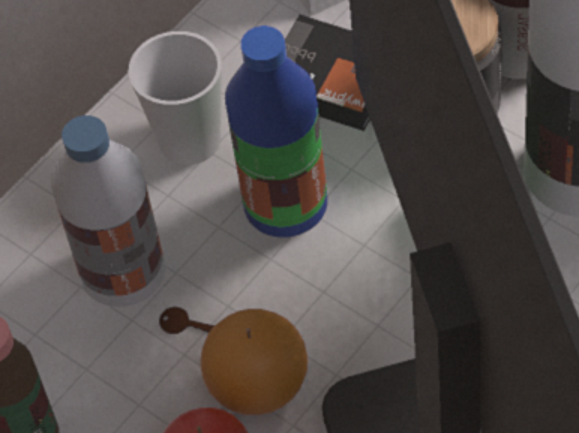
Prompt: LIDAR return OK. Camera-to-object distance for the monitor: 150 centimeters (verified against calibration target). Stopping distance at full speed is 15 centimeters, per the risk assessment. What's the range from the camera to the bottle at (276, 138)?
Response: Depth: 186.2 centimeters.

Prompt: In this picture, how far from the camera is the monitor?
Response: It's 150 centimeters.

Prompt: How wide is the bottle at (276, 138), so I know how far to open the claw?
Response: 8.3 centimeters

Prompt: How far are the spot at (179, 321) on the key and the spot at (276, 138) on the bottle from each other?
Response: 22.3 centimeters

